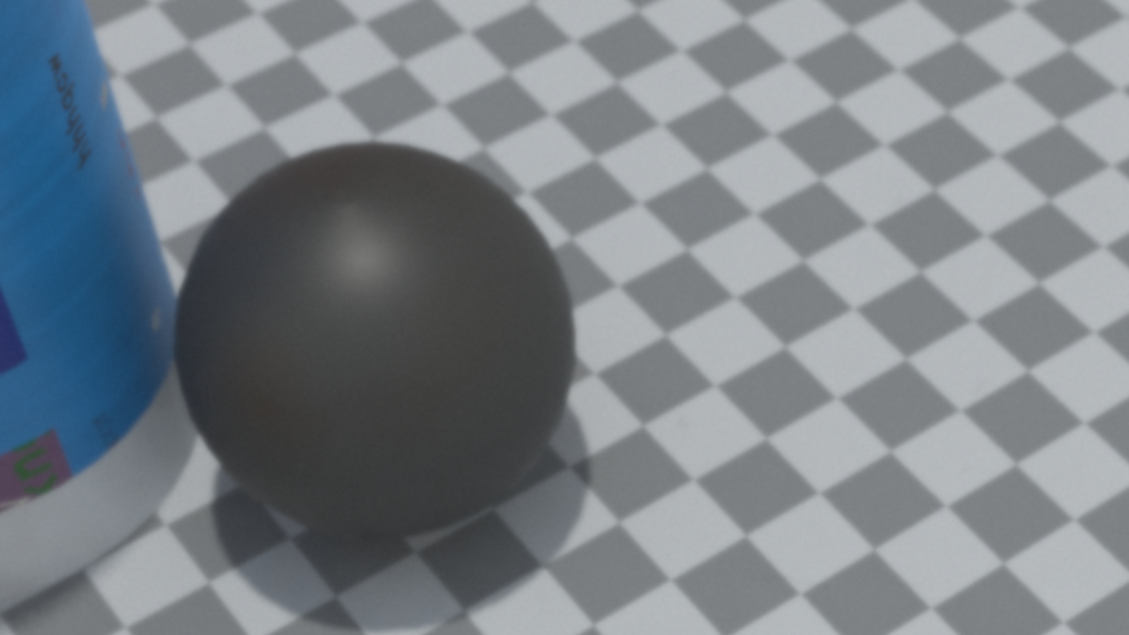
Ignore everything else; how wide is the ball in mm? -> Maybe 46 millimeters.
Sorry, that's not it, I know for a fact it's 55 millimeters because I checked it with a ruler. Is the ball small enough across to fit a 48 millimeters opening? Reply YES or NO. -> NO
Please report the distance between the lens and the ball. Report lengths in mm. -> The camera is 328 millimeters from the ball.
